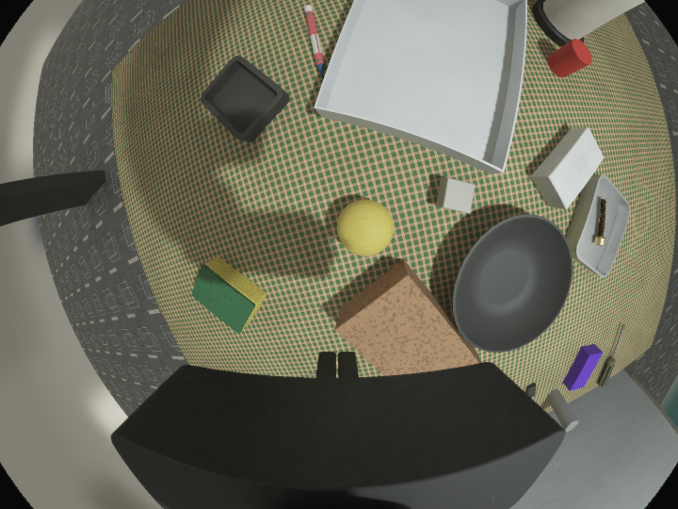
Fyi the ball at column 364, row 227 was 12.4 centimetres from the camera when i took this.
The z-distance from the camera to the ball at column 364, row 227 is 12.4 centimetres.
